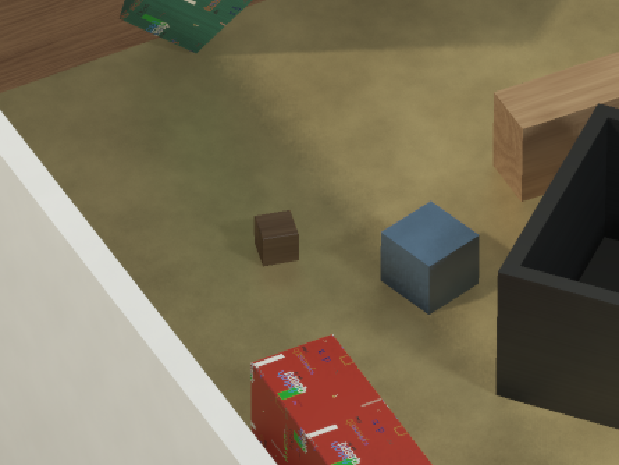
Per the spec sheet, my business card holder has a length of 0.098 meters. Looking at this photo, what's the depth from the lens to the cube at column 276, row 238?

5.4 meters, roughly.

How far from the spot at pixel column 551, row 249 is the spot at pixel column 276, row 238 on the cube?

I get 0.2 meters.

